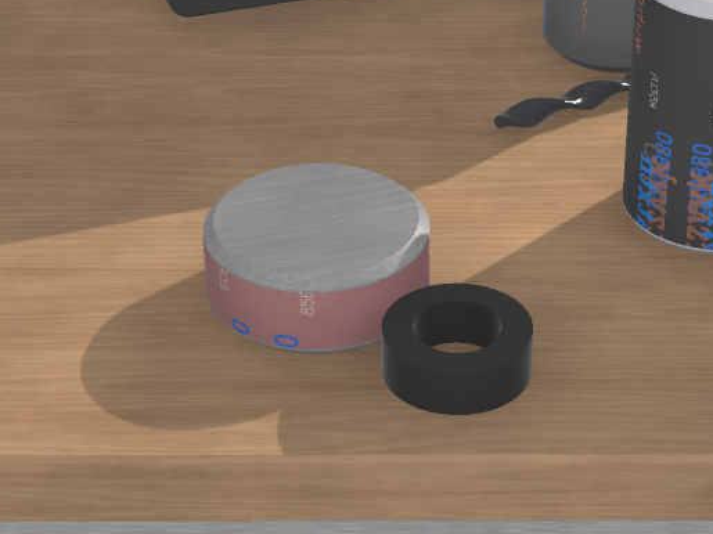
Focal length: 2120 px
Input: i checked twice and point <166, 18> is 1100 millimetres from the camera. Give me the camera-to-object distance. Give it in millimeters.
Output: 1100
